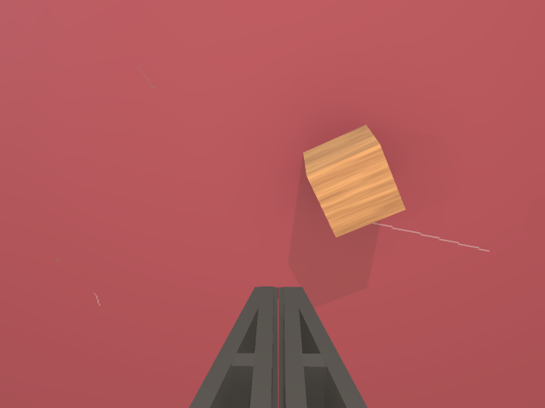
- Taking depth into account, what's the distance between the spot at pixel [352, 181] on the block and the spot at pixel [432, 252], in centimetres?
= 6.4
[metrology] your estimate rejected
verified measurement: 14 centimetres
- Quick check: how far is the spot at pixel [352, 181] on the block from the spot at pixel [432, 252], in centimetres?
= 14
